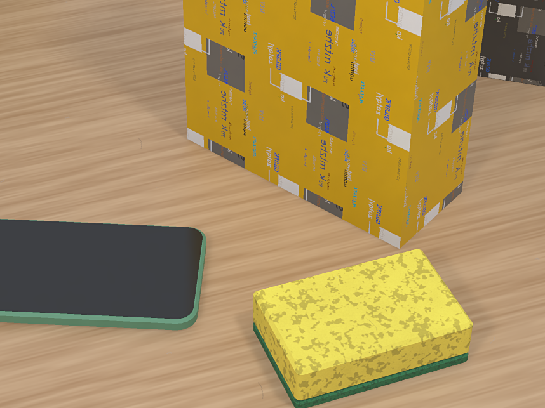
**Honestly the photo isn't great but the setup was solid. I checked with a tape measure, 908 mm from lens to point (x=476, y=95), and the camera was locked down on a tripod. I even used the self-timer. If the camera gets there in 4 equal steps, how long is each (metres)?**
0.227 metres

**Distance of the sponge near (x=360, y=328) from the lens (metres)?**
roughly 0.708 metres

